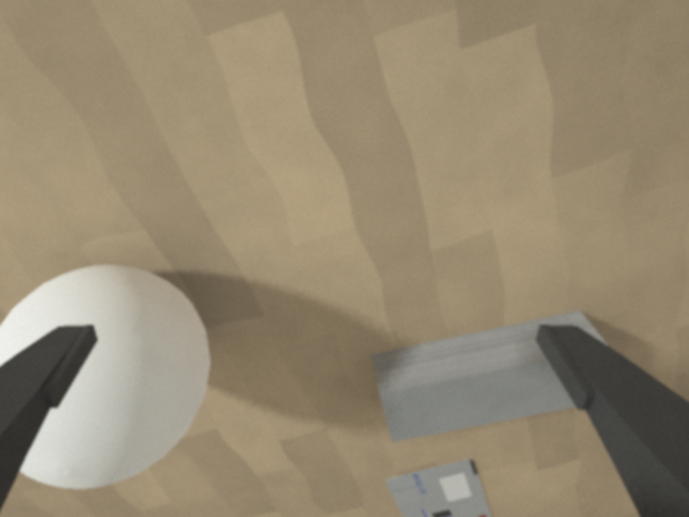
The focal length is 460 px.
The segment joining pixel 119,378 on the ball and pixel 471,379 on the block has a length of 14.6 centimeters.
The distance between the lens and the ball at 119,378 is 13.5 centimeters.
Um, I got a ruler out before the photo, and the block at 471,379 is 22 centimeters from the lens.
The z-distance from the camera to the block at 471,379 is 22 centimeters.
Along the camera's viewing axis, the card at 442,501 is 32.7 centimeters out.
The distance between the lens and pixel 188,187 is 17.1 centimeters.
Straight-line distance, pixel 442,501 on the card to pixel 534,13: 29.6 centimeters.
